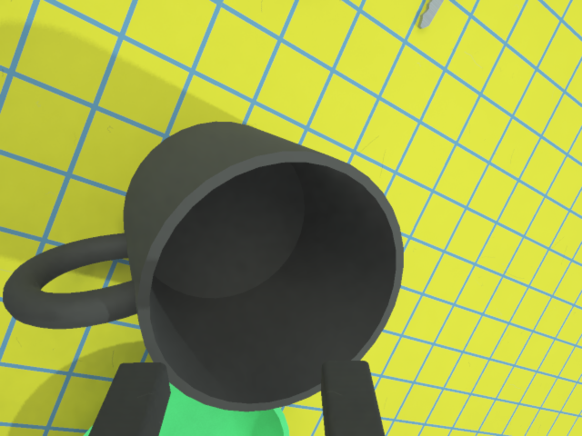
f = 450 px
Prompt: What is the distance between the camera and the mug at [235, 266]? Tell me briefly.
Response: The depth of the mug at [235, 266] is 0.208 m.

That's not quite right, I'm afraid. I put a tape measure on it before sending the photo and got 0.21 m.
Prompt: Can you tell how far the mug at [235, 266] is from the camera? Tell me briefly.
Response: The camera depth at the mug at [235, 266] is 0.21 m.

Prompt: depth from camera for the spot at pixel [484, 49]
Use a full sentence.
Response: The distance between the lens and the spot at pixel [484, 49] is 0.232 m.

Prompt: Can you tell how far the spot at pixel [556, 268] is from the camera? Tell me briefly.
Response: The depth of the spot at pixel [556, 268] is 0.309 m.

